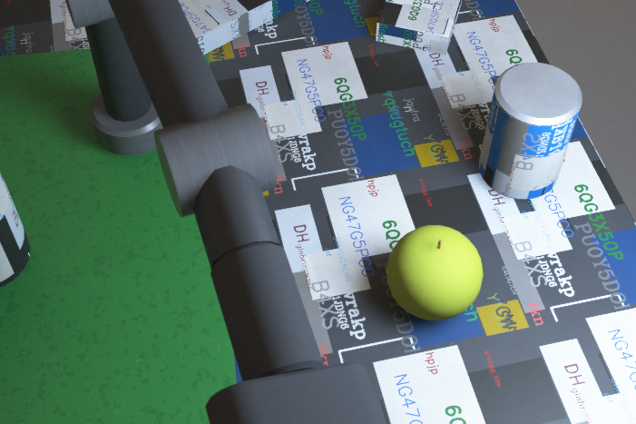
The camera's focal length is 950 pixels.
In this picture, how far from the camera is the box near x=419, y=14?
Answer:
Roughly 994 millimeters.
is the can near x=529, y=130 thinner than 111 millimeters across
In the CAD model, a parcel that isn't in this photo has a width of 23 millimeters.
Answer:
yes
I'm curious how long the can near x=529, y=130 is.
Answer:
125 millimeters, roughly.
